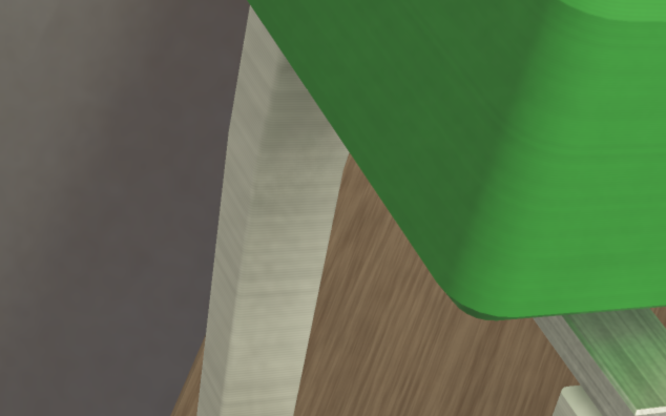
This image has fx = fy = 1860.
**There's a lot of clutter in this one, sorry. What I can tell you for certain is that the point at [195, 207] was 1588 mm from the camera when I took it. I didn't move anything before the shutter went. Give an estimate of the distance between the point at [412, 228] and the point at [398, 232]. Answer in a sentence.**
Between the point at [412, 228] and the point at [398, 232], the distance is 602 mm.

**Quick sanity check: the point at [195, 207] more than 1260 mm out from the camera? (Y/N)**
Y

